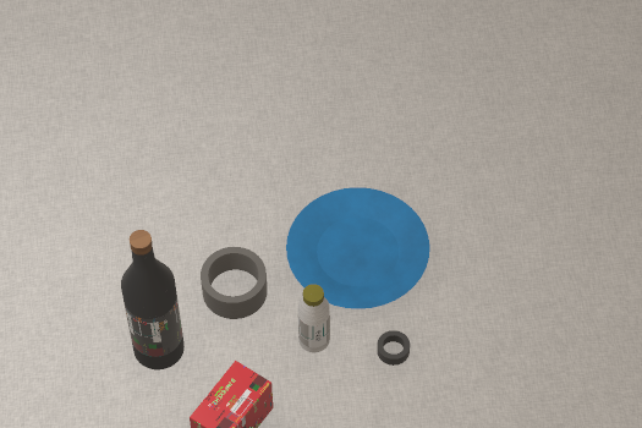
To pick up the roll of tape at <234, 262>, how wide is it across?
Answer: 0.1 m
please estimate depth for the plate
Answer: 2.81 m
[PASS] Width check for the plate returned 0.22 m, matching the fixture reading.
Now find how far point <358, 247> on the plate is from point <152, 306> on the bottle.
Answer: 0.41 m
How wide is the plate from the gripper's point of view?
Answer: 0.22 m
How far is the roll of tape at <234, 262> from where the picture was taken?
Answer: 2.84 m
